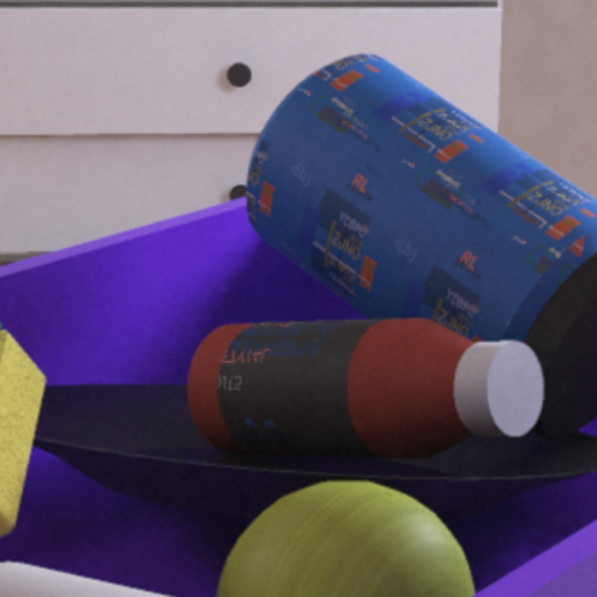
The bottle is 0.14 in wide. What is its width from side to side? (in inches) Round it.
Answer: Roughly 2 in. The 0.14 in figure must have the wrong number or unit.
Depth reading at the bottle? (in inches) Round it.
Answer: 23 in
